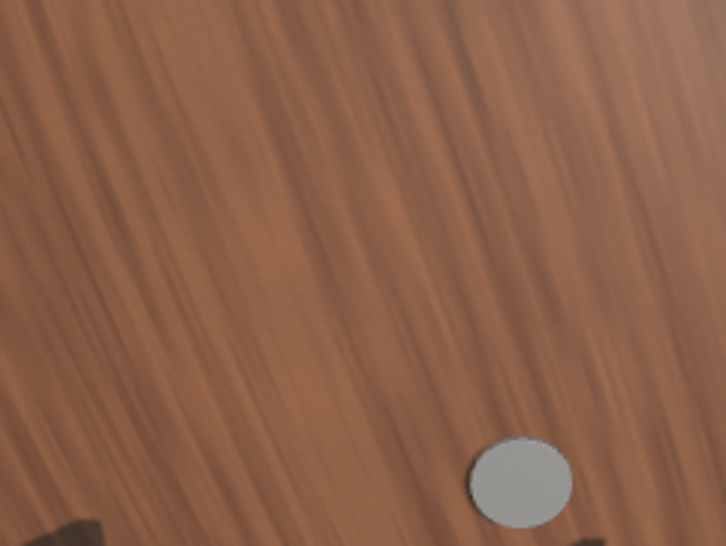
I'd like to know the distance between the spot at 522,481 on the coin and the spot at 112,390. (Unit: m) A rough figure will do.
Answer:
approximately 0.08 m
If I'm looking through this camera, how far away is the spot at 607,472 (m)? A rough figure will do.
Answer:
approximately 0.19 m
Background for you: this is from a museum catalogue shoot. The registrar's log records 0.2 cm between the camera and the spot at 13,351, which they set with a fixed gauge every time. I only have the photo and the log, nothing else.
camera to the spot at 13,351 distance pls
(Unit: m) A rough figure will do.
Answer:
It looks closer to 0.2 m, so I'd double-check that 0.2 cm.
